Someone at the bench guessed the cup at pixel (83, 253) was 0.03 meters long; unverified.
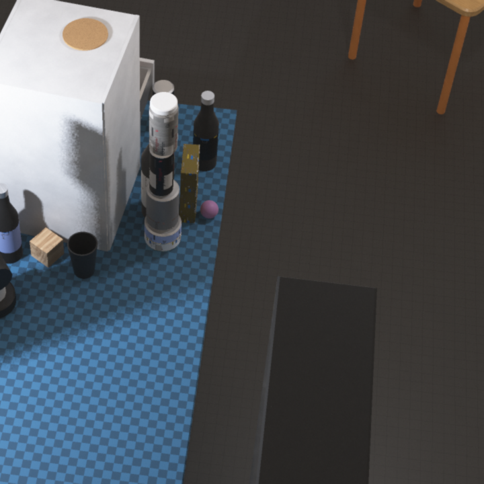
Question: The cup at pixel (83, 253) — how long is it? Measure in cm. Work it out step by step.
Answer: Distance ≈ 282.7 cm
Edges: (82, 232), (82, 278)
Size in the image = 278 - 232 = 46 px
Focal length ≈ 1250 px
Physical size = distance * size in the image / focal length = 282.7 * 46 / 1250 = 10.4 cm
